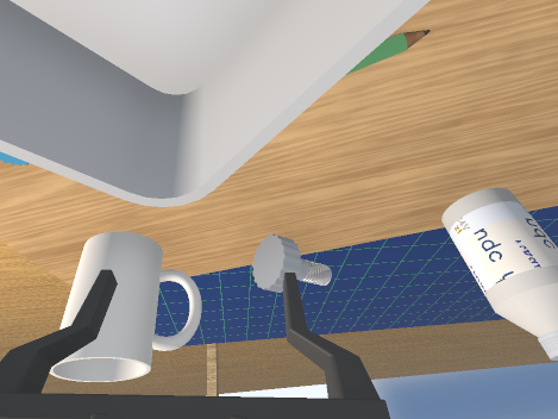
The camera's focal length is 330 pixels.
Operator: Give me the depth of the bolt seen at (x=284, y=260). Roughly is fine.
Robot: 27 cm
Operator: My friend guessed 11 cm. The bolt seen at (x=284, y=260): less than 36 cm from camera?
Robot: yes
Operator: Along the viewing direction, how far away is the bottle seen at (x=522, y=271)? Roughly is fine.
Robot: 25 cm
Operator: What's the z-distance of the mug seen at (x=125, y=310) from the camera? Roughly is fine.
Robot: 23 cm
